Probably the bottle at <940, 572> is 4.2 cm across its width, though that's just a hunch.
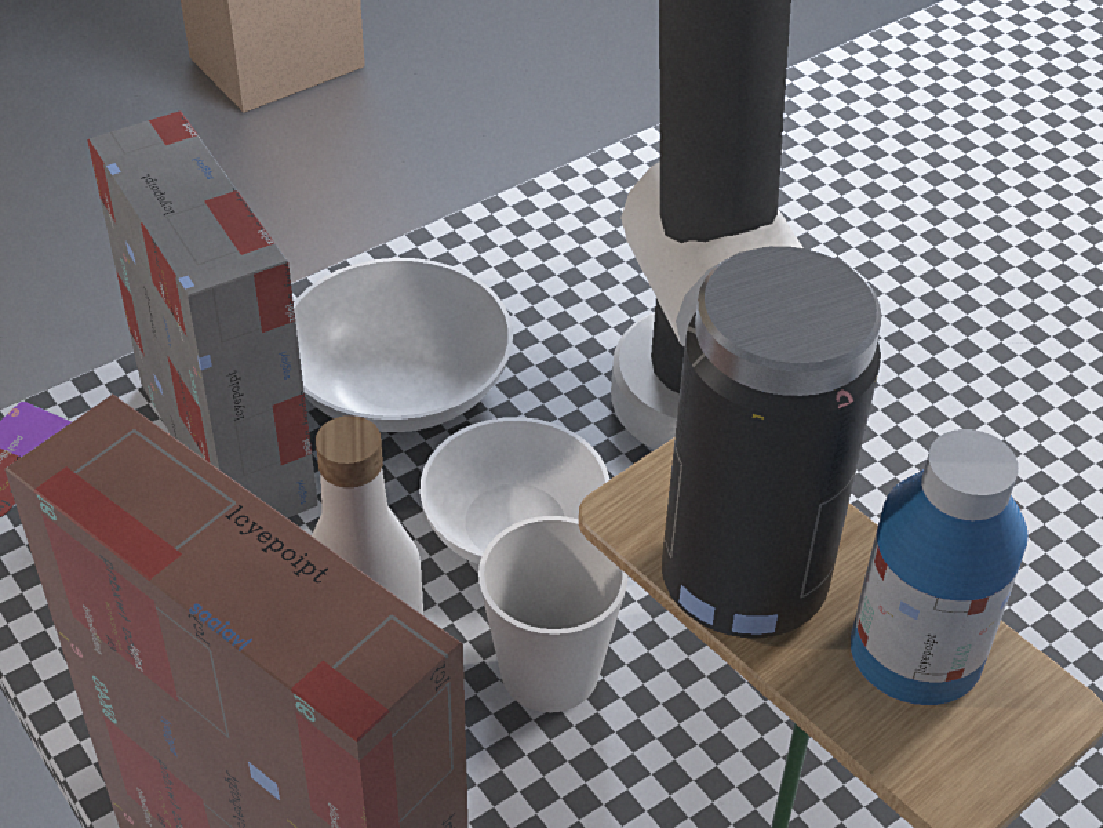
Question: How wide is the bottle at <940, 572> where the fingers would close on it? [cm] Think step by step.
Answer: Distance from the camera ≈ 59.1 cm
Opposite edges: (875, 543), (1011, 589)
Size in the image = √((1011 − 875)² + (589 − 543)²) = 144 px
Focal length ≈ 1690 px
Real size = distance from the camera × size in the image / focal length = 59.1 × 144 / 1690 = 5.0 cm
